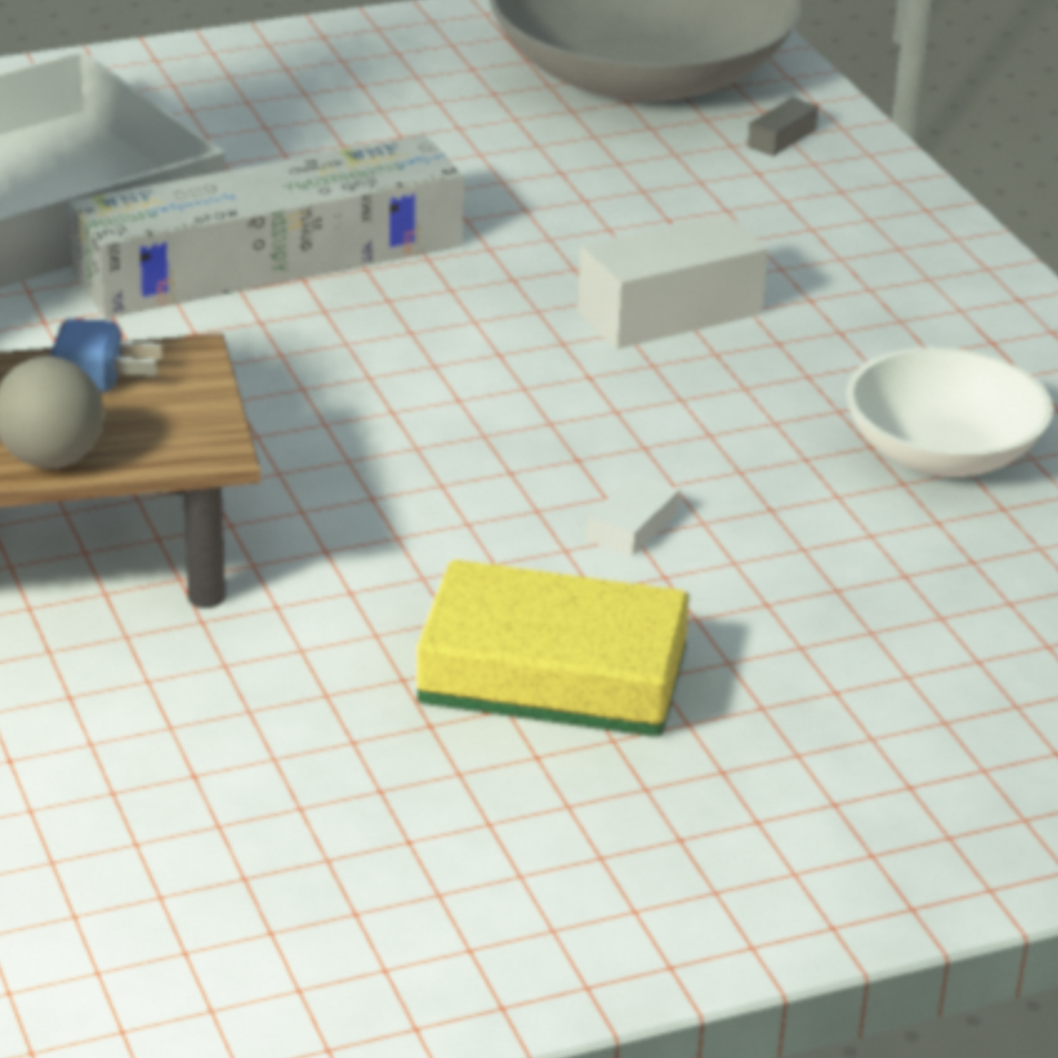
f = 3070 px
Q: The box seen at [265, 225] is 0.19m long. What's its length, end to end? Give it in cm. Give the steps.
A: True span = 19.0 cm (given)
So the length is 19.0 cm.
